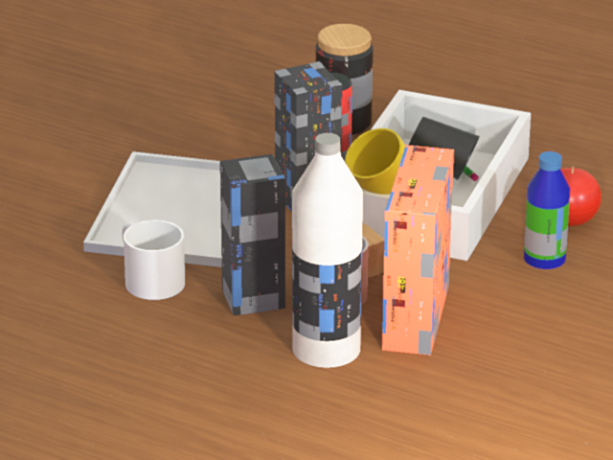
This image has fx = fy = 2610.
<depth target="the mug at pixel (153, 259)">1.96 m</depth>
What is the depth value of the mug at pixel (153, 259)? 1.96 m
